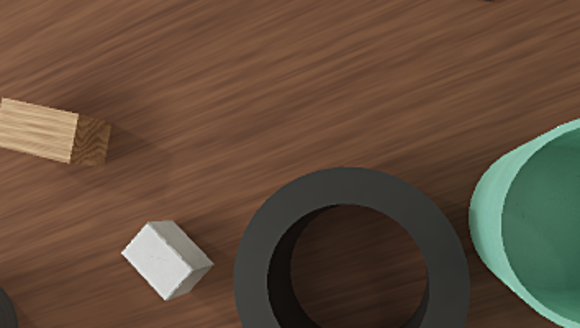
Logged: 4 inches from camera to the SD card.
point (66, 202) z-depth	13 inches.
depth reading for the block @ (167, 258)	11 inches.
